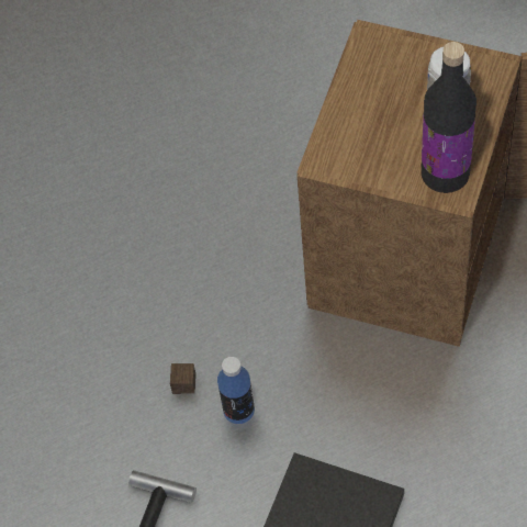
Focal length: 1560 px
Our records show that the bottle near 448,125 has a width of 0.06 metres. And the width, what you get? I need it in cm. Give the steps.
Actual size = 6.0 cm, as given
Answer: 6.0 cm
